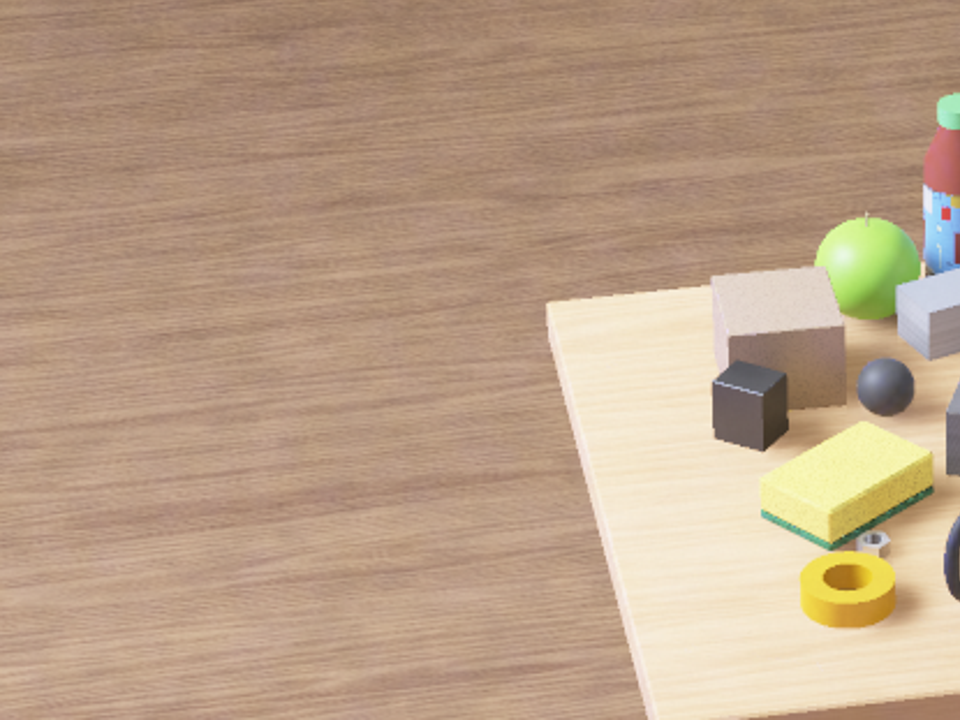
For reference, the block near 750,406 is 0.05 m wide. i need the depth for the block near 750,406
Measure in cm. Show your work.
Physical size = 5.0 cm (given)
Endpoints: (713, 405), (787, 405)
Size in pixels = 787 - 713 = 74 px
Focal length ~ 4510 px
Distance = focal length * physical size / size in pixels = 4510 * 5.0 / 74 = 304.7 cm
